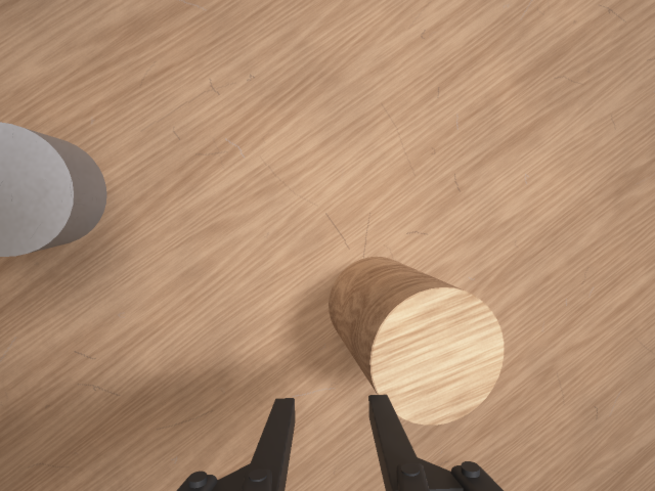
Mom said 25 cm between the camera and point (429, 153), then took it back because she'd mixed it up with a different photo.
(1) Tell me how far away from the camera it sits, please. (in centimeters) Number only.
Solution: 23.7
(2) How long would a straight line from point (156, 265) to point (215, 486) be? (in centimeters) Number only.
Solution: 13.8
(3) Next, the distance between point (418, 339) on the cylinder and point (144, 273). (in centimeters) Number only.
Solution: 14.5
